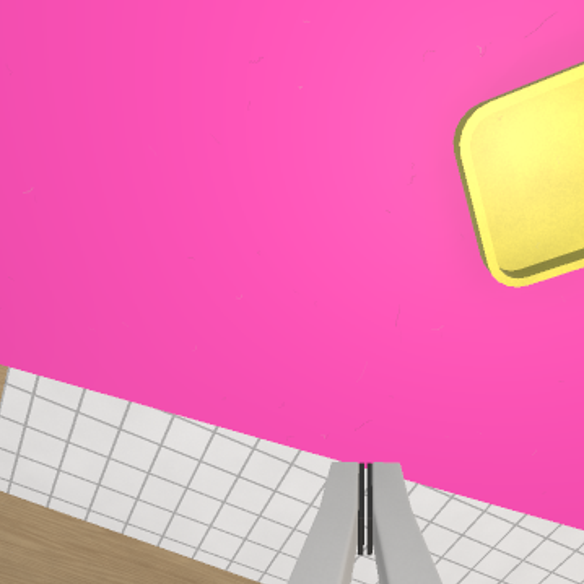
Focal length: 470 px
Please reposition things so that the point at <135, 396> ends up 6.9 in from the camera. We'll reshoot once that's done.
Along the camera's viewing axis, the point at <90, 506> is 9.8 in out.
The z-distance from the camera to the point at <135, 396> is 8.5 in.
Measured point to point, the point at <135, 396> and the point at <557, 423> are 7.5 in apart.
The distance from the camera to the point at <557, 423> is 7.5 in.
